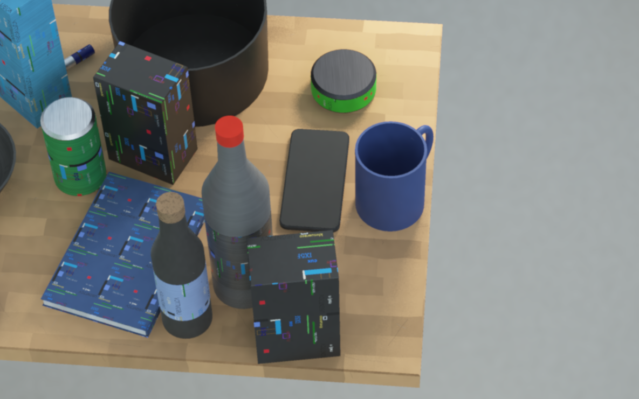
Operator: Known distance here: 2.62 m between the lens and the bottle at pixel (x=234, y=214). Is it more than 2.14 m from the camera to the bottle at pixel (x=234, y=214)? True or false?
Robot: True.
